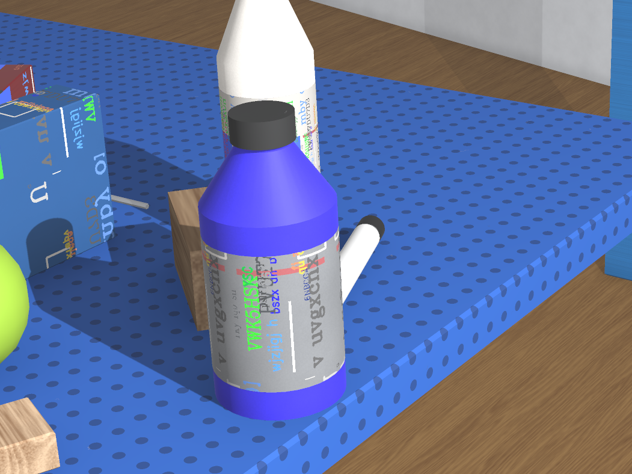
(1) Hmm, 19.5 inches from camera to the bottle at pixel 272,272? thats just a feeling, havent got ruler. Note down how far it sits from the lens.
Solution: 25.4 inches
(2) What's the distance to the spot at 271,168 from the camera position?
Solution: 25.2 inches
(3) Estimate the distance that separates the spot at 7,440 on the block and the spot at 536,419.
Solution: 66.8 inches
